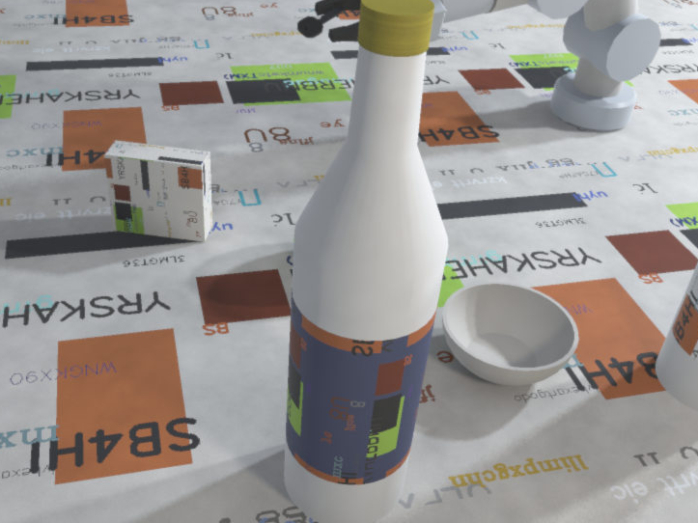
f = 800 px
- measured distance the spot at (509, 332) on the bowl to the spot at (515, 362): 0.032 m.
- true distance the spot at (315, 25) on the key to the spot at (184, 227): 0.223 m.
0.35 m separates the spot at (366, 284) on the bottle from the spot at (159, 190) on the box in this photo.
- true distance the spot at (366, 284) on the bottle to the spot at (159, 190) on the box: 0.35 m.
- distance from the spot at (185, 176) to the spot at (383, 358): 0.323 m.
